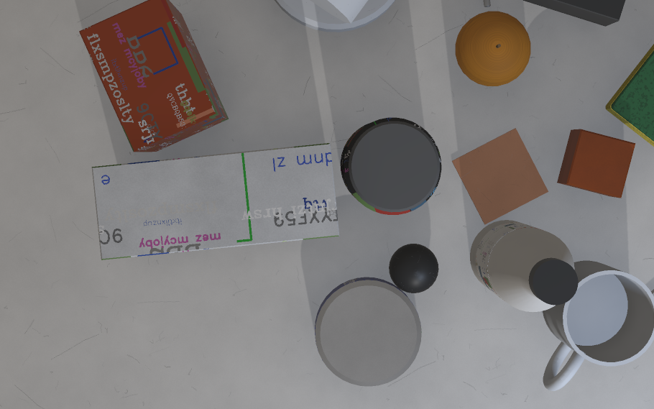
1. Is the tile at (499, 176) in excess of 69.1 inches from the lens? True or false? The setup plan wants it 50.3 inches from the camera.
False.
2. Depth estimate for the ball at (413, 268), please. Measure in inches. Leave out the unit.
45.5
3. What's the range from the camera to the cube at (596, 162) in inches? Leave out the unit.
45.3
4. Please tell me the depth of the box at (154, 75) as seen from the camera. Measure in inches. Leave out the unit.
40.4
